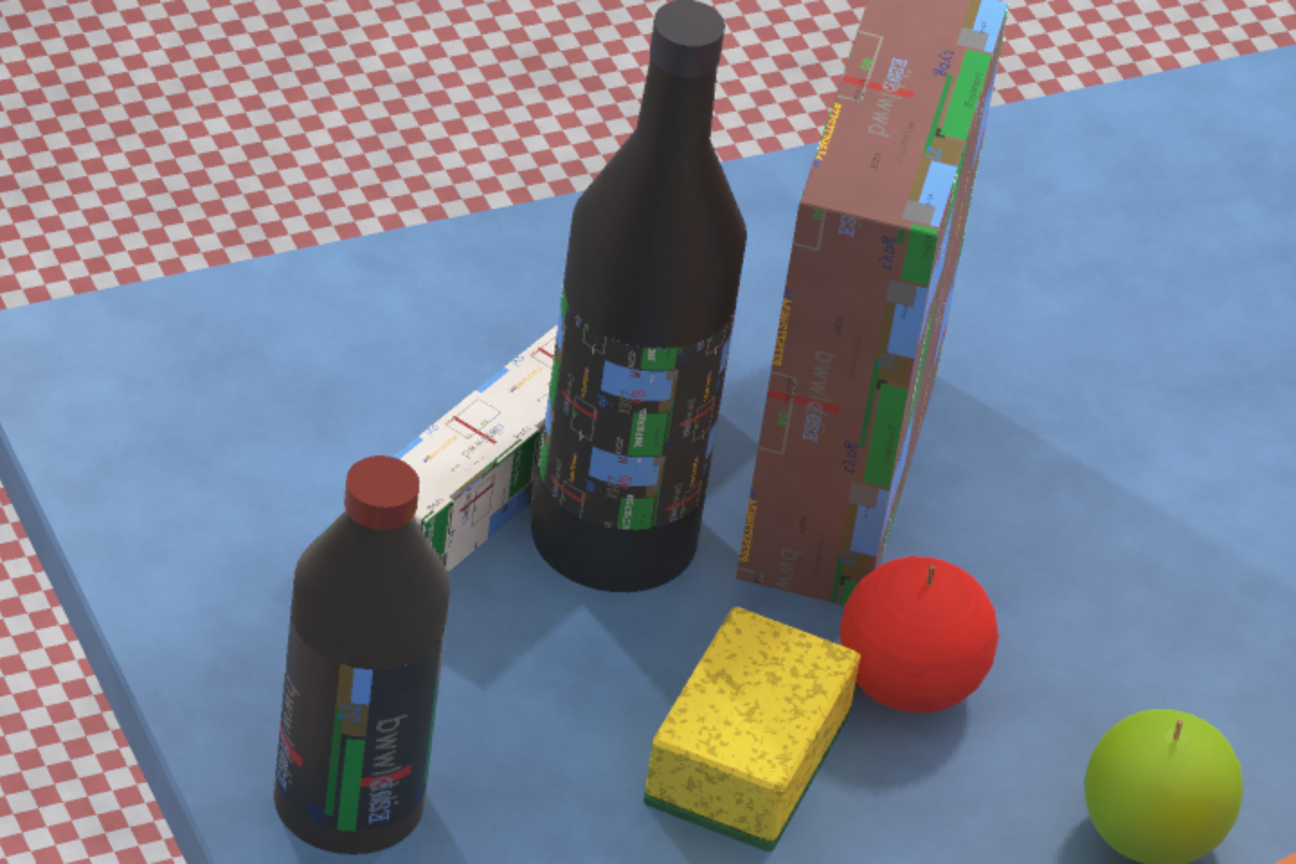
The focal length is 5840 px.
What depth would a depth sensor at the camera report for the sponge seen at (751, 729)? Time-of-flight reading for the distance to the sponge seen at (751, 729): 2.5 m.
2.5 m
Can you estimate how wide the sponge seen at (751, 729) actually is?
0.07 m
